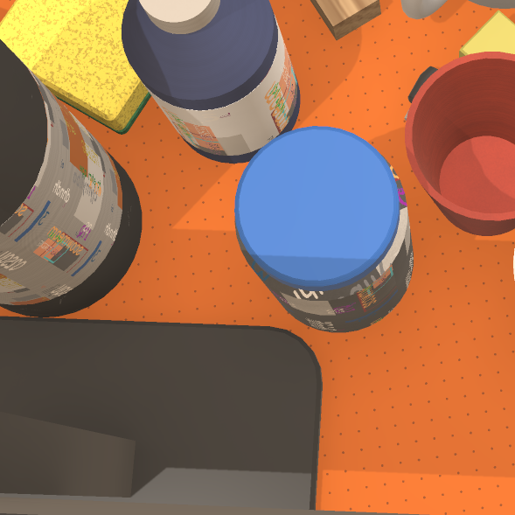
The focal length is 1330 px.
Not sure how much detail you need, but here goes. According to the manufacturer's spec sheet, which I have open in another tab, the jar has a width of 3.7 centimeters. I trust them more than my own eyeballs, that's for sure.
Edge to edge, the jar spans 3.7 centimeters.
